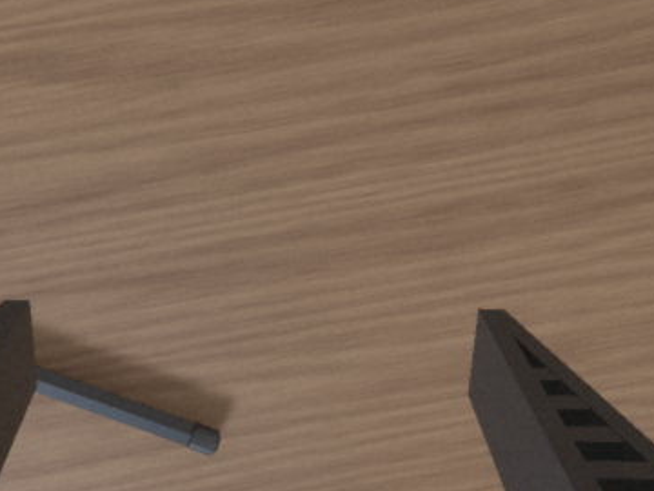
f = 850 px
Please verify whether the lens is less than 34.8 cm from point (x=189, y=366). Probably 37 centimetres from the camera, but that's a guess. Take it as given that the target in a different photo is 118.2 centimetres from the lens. Yes.
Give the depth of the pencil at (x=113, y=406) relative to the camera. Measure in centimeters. 26.7 cm.
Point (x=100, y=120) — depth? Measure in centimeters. 24.1 cm.
